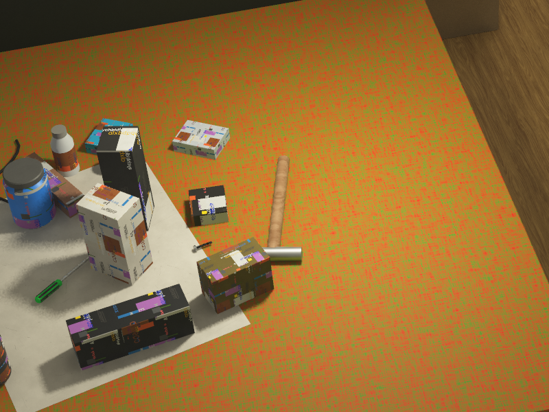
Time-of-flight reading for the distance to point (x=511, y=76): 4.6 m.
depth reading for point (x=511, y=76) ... 4.6 m
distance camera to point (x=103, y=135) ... 2.72 m
